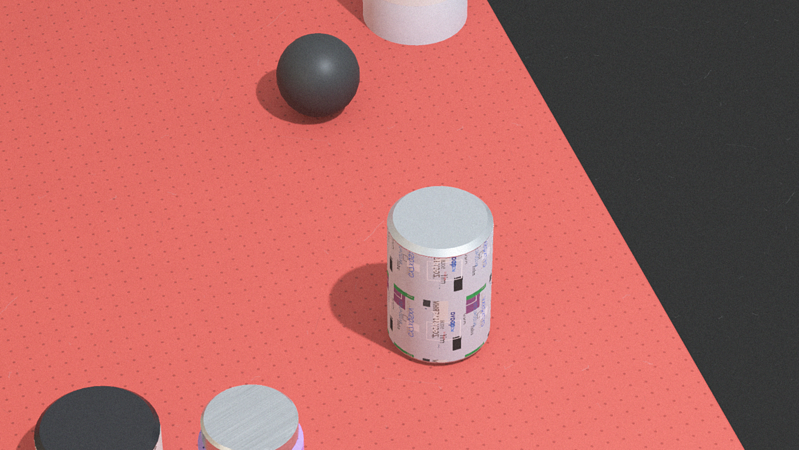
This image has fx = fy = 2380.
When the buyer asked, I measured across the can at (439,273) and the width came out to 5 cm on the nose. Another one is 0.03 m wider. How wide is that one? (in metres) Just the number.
0.08
